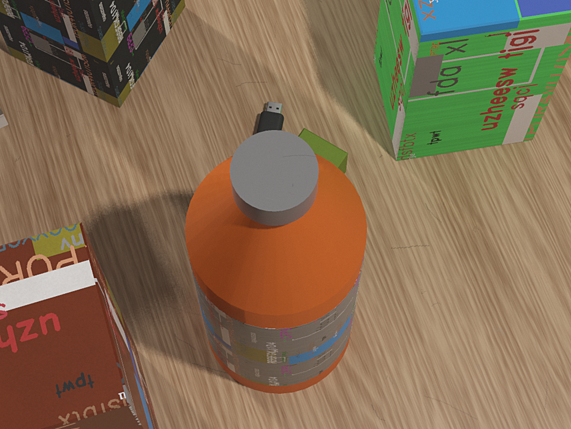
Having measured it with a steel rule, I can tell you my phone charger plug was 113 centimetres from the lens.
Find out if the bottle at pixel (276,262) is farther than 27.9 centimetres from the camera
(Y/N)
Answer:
Y
